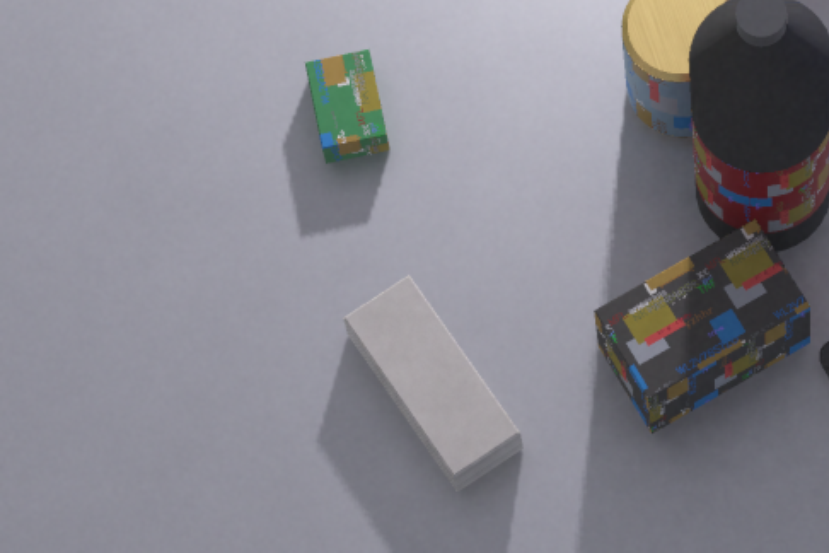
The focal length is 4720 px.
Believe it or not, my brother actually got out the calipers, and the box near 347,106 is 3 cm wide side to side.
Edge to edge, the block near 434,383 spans 4 cm.
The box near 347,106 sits 219 cm from the camera.
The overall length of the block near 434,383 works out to 10 cm.
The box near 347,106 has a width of 3 cm.
